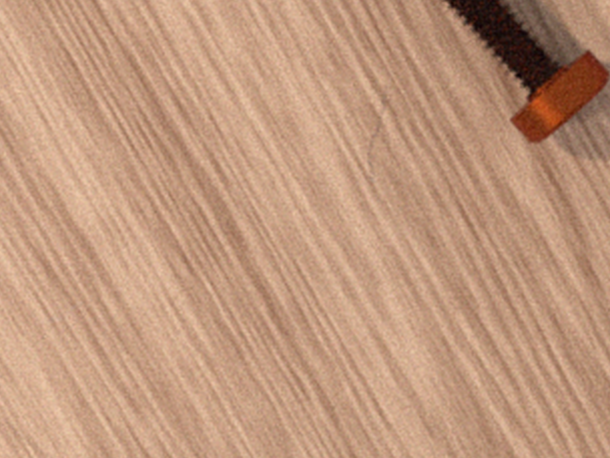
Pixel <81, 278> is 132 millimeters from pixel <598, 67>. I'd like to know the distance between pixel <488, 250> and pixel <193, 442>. 86 millimeters
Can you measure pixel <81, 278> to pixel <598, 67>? 132 millimeters
